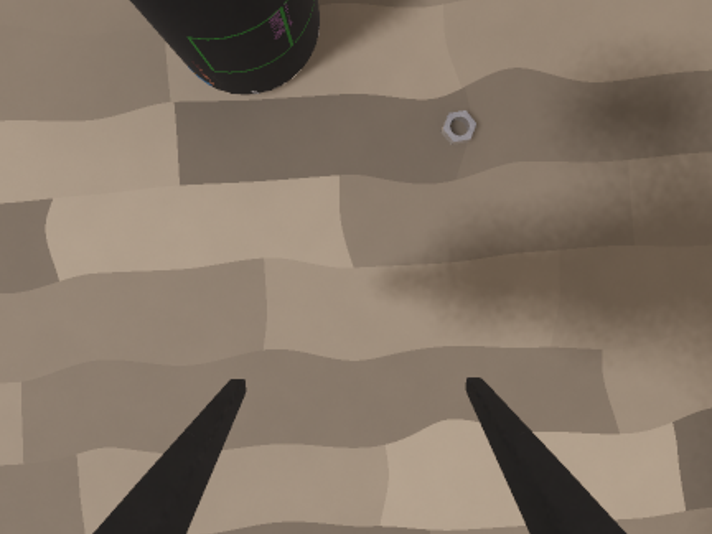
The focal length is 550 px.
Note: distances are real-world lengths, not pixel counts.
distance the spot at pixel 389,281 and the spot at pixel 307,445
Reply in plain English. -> As the crow flies, the spot at pixel 389,281 to the spot at pixel 307,445 is 8.3 centimeters.
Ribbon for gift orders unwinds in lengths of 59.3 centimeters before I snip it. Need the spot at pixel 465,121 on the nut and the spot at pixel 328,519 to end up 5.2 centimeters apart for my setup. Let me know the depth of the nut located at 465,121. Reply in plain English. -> The nut located at 465,121 has a depth from the camera of 24.1 centimeters.
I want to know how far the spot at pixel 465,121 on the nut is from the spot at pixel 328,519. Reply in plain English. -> In the real scene, the spot at pixel 465,121 on the nut and the spot at pixel 328,519 are separated by 18.8 centimeters, point to point.
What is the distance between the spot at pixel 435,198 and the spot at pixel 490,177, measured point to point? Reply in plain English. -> A straight line from the spot at pixel 435,198 to the spot at pixel 490,177 would be 2.6 centimeters long.
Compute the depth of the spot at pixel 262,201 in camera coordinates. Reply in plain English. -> Relative to the camera, the spot at pixel 262,201 sits at a depth of 24.6 centimeters.
